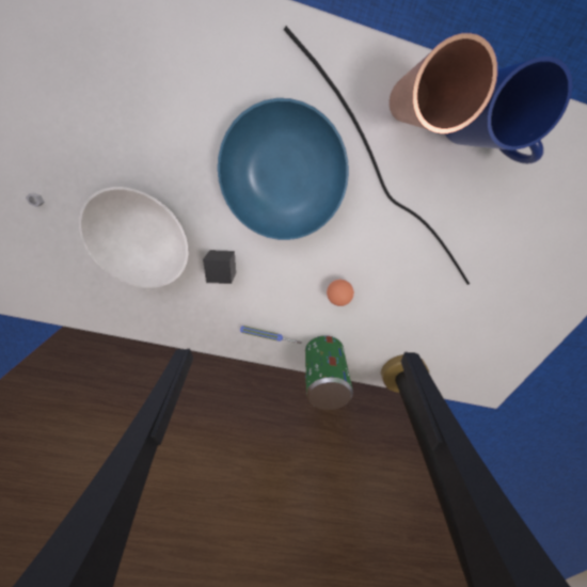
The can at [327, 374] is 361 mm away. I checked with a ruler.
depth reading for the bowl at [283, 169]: 309 mm
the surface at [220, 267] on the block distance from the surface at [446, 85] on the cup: 287 mm
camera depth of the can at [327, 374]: 361 mm
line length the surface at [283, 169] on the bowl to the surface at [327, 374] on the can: 255 mm
